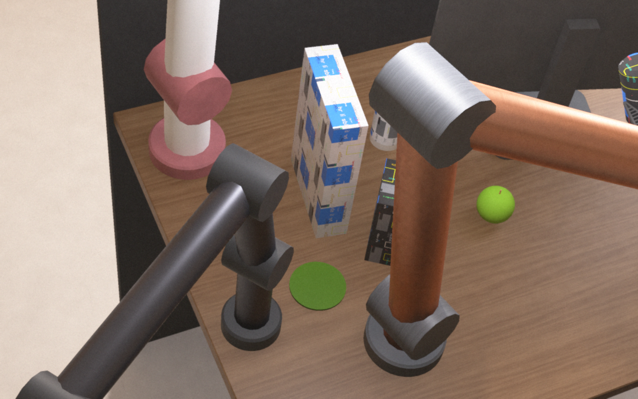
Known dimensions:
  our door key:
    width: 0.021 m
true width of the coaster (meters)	0.1
